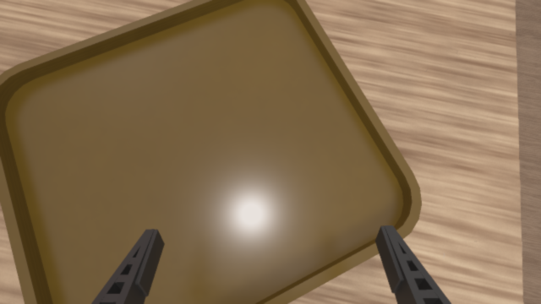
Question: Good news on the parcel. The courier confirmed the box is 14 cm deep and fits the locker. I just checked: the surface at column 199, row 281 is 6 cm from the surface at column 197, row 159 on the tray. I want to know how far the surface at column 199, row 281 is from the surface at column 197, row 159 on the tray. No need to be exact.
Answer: 6 cm

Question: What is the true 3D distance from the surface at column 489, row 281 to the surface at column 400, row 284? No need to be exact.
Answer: about 9 cm

